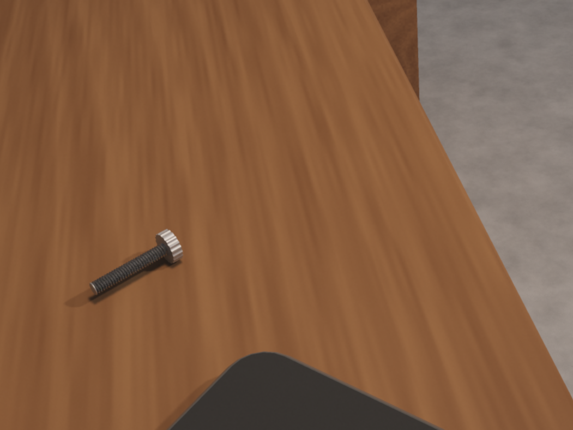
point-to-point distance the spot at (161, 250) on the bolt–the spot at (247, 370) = 57mm
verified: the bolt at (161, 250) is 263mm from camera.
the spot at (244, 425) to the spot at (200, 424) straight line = 10mm
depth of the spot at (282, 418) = 207mm
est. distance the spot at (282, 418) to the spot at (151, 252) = 75mm
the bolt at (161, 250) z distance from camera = 263mm
